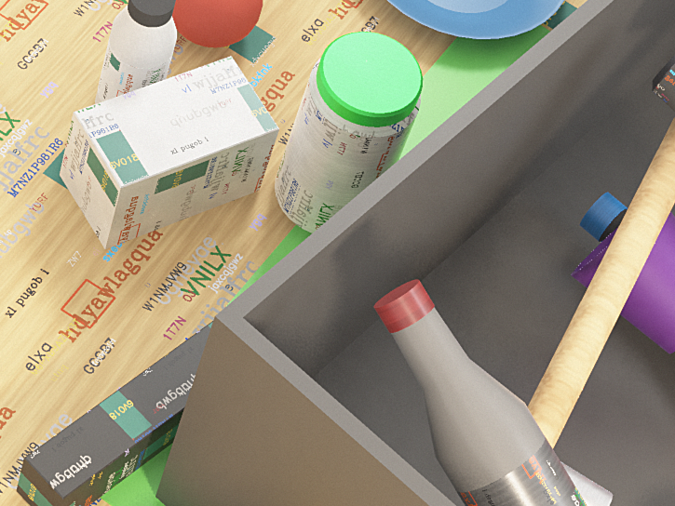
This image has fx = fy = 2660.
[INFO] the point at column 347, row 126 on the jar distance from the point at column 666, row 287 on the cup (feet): 0.7
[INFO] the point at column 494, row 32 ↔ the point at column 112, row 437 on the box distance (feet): 1.5
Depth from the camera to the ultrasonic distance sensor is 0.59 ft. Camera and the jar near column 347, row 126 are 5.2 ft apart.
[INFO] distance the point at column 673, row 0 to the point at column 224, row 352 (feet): 1.5
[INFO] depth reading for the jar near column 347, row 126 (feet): 5.2
